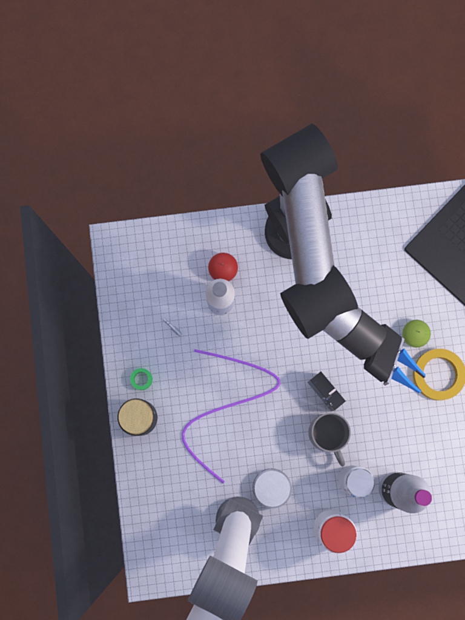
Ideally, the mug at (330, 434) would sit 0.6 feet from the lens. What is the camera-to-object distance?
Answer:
It's about 6.6 feet away.
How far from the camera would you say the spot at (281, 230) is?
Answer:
Depth: 6.1 feet.
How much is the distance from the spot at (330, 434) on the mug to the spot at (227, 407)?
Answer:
It's about 0.8 feet.
